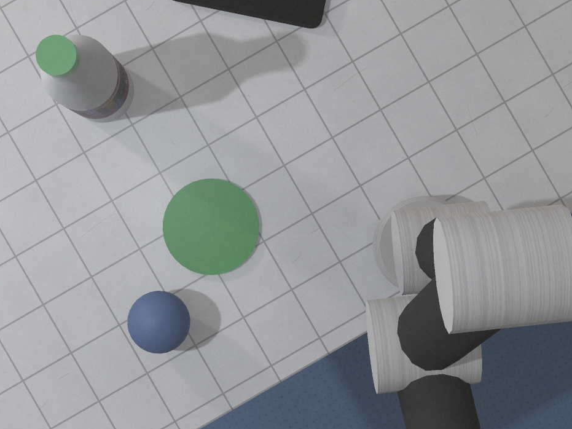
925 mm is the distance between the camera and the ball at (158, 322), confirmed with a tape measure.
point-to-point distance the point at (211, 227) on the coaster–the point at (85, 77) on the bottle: 199 mm
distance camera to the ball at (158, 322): 925 mm
